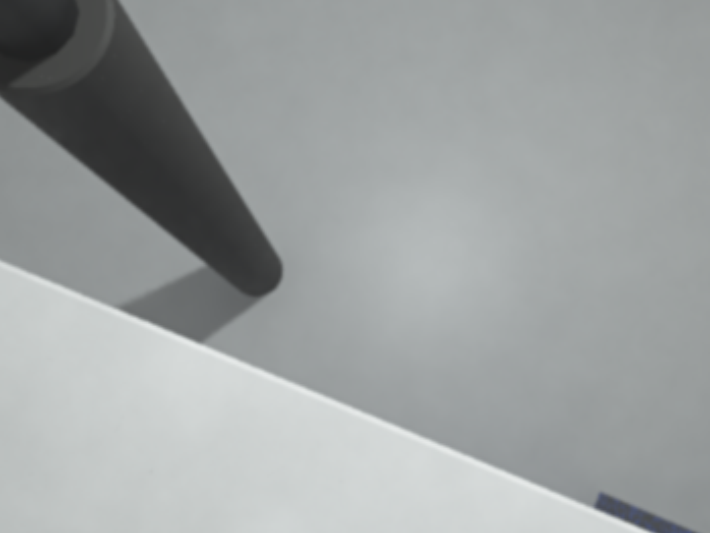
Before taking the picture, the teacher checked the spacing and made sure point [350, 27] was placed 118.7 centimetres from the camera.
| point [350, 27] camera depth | 118.7 centimetres |
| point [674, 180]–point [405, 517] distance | 94.6 centimetres |
